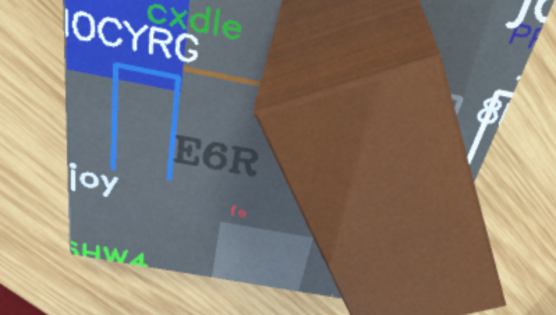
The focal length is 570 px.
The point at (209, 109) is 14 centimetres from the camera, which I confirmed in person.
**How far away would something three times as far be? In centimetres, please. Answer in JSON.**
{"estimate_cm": 42}

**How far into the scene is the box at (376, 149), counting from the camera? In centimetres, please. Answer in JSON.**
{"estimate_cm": 7.7}

